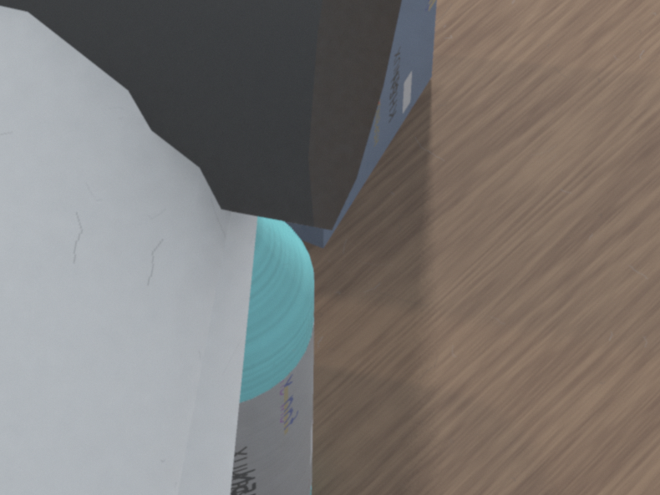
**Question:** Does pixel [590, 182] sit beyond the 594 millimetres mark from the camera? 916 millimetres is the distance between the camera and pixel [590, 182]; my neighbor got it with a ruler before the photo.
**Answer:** Yes.

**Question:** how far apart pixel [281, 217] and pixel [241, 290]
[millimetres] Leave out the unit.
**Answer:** 49

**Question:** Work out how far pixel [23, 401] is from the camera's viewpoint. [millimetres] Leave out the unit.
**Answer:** 387

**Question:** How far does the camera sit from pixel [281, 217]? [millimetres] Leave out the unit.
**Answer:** 419

